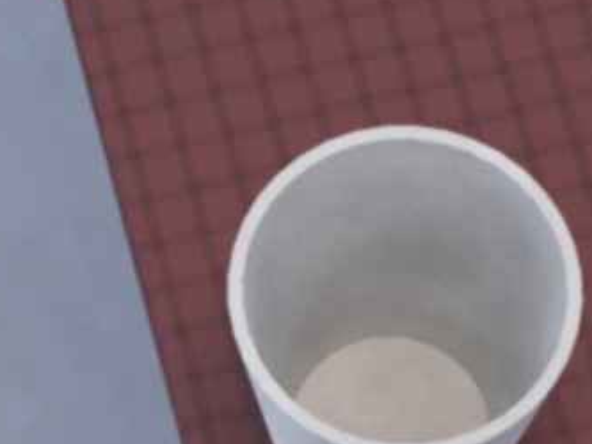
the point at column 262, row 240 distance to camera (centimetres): 91.3
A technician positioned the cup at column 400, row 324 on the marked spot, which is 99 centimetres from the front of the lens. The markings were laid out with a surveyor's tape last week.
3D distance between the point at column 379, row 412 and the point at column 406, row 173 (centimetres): 8.8
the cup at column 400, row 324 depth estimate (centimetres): 99
